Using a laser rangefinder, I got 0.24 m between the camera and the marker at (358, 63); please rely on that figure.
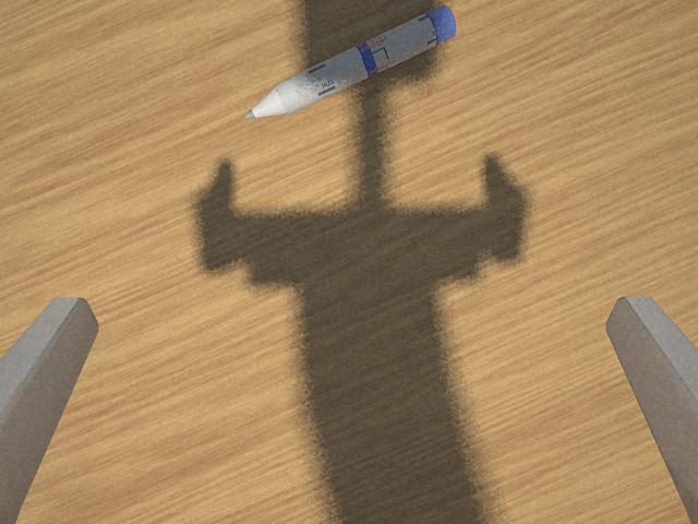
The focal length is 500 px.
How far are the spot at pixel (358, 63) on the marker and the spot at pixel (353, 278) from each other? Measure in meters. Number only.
0.11
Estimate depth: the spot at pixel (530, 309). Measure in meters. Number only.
0.29
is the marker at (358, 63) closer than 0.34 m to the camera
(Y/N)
Y.
